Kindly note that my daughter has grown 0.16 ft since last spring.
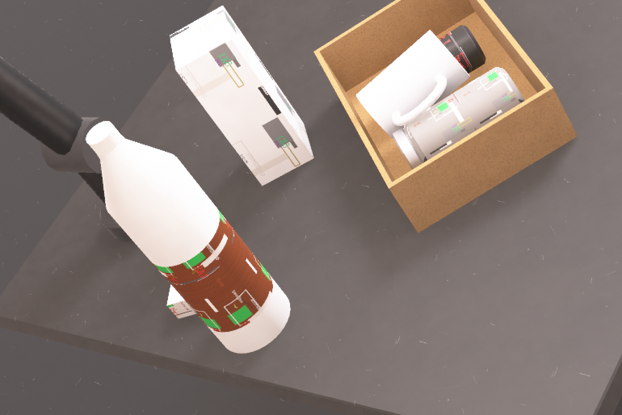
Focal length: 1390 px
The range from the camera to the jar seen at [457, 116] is 4.9 ft.
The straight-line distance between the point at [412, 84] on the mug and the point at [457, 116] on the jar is 0.2 ft.
